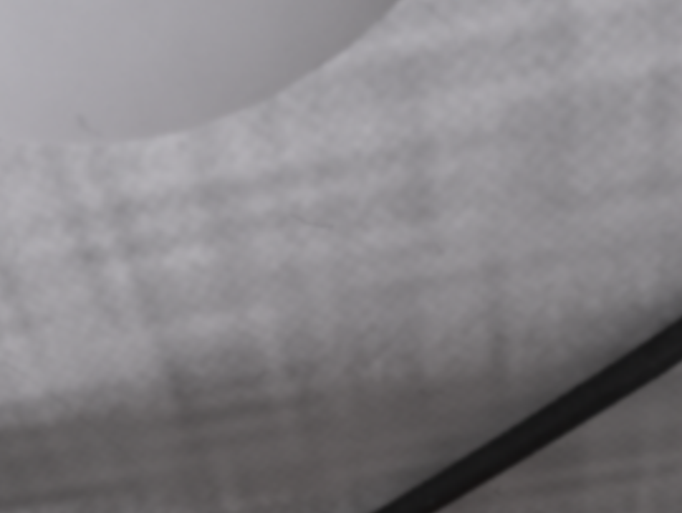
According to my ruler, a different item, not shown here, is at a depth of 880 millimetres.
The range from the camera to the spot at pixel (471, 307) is 136 millimetres.
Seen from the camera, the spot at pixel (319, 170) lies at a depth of 121 millimetres.
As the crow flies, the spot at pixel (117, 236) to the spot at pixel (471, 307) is 47 millimetres.
